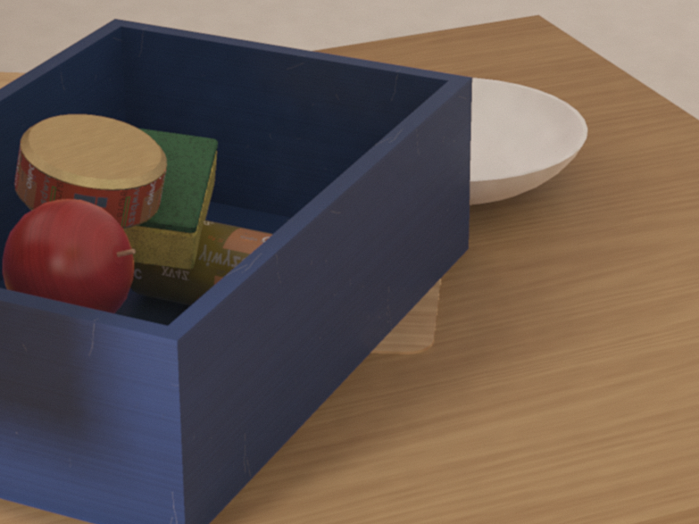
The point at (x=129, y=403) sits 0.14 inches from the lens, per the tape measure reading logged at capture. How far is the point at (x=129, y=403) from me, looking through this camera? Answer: It looks closer to 42 inches, so I'd double-check that 0.14 inches.
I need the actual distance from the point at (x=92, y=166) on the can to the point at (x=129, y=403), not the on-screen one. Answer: about 7.8 inches
